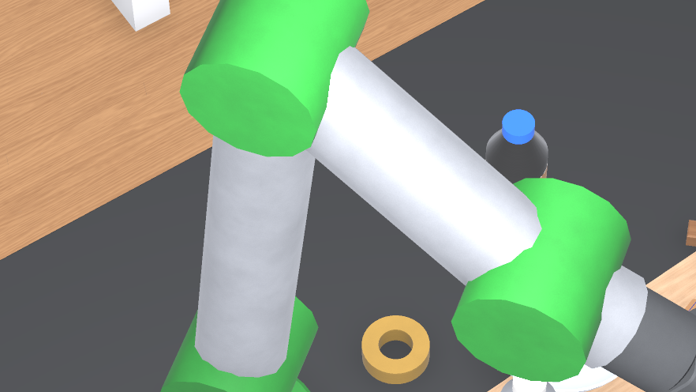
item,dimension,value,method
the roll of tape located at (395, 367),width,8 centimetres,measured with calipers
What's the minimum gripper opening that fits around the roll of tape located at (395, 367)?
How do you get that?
Actual span: about 8.0 cm (your figure)
So the width is 8.0 cm.
